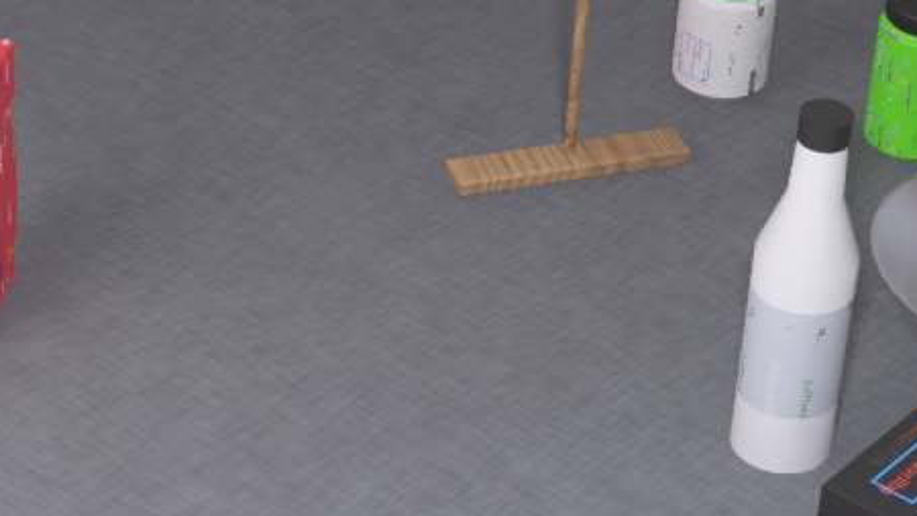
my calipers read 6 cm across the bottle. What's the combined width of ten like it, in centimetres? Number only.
60
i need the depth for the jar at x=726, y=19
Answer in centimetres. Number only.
239
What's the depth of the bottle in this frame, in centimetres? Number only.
203
